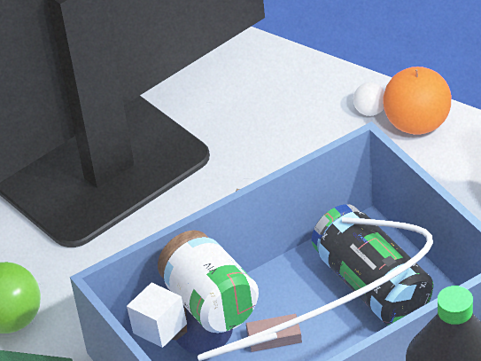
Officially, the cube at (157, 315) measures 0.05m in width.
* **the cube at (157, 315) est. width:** 0.05m
